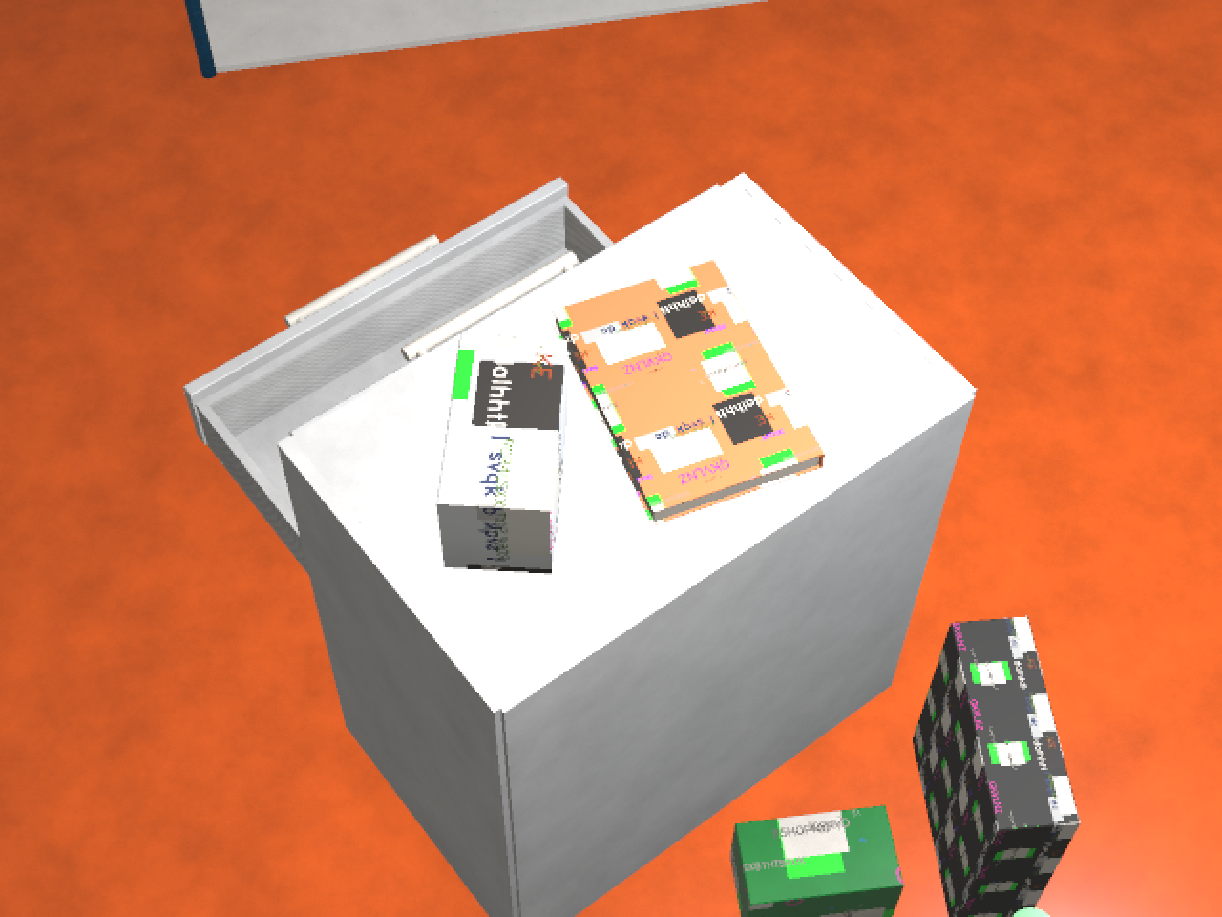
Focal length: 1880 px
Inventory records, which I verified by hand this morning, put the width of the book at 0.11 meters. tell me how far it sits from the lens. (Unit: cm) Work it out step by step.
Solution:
True span = 11.0 cm, as given
Endpoints: (605, 429), (764, 350)
Span in pixels = sqrt((764 - 605)^2 + (429 - 350)^2) = 178 px
Depth = focal length * true span / span in pixels = 1880 * 11.0 / 178 = 116.2 cm
